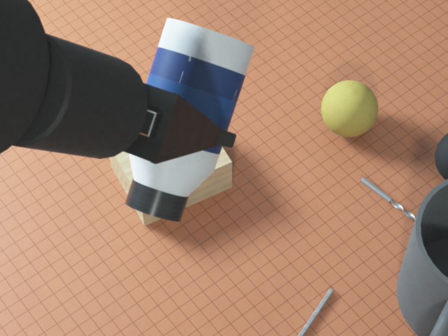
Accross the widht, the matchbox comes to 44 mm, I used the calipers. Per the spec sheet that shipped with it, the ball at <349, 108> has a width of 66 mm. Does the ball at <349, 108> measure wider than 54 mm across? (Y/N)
Y
